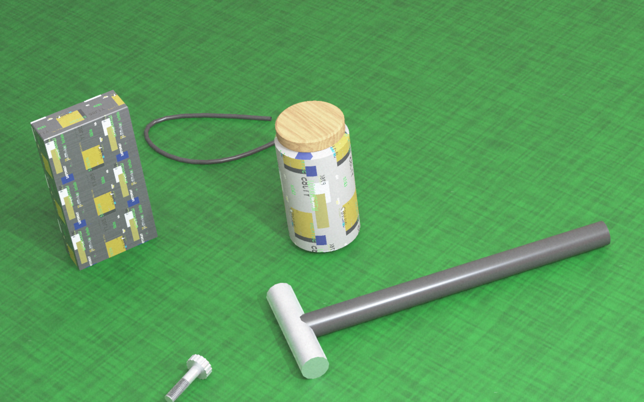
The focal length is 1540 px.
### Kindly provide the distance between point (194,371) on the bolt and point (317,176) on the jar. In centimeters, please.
It comes to 22 cm.

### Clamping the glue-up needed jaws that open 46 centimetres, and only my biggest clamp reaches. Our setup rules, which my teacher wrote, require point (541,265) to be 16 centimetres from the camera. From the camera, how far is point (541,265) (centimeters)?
Looks like 150 cm.

